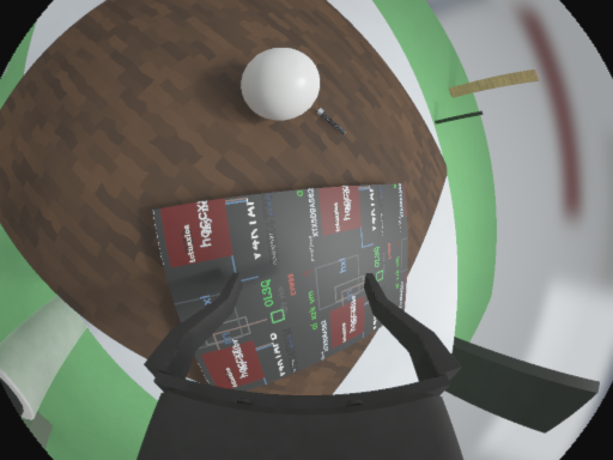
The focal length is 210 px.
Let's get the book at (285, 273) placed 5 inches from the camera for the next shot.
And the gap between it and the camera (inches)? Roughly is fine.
6 inches
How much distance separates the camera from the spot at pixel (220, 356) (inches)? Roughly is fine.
5 inches
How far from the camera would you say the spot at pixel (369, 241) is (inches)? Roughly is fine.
8 inches
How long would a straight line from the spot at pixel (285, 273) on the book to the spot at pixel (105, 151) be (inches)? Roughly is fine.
7 inches
